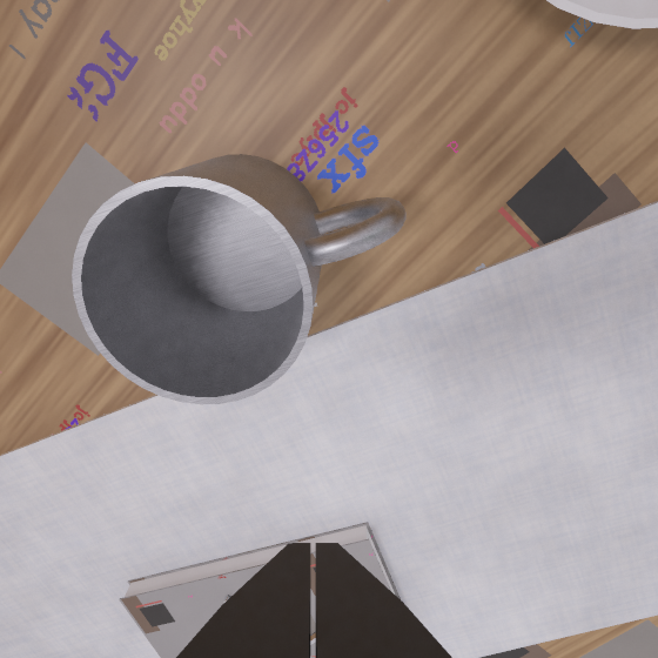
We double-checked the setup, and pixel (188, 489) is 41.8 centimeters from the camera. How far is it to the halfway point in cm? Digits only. 20.9
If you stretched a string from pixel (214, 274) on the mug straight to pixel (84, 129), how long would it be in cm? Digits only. 11.8
